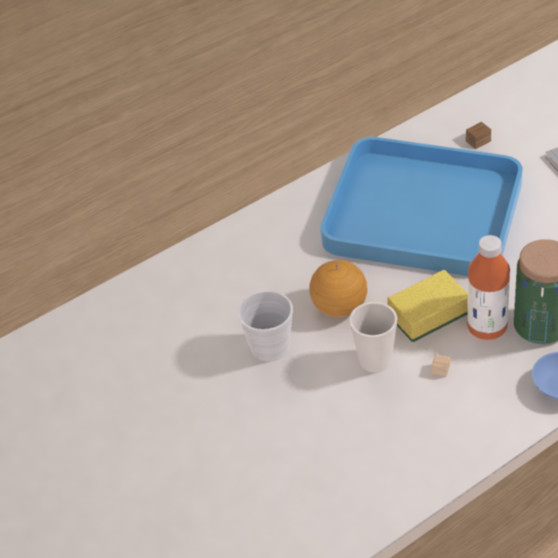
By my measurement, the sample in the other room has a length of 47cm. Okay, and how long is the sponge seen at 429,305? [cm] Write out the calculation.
Depth ≈ 203.5 cm
Edge pixels: (396, 321), (462, 288)
Size in the image = sqrt((462 - 396)^2 + (321 - 288)^2) = 74 px
Focal length ≈ 1430 px
Physical size = depth * size in the image / focal length = 203.5 * 74 / 1430 = 10.5 cm
